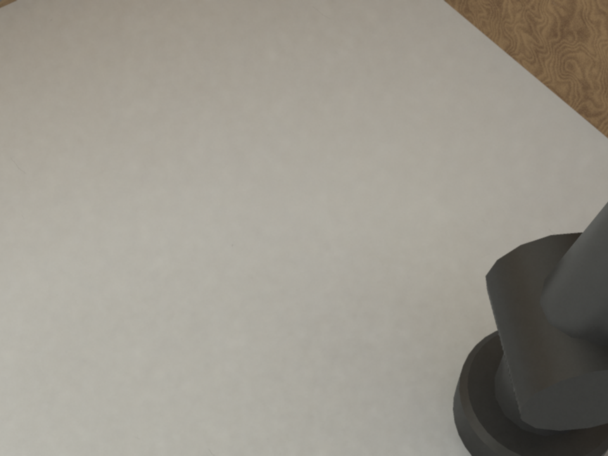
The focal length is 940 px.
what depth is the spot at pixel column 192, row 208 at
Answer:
639 millimeters
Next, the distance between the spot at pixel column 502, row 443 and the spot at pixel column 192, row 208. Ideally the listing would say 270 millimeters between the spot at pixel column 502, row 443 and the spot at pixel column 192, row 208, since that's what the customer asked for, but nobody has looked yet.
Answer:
259 millimeters
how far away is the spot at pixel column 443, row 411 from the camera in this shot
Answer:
555 millimeters
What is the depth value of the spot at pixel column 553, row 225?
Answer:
631 millimeters
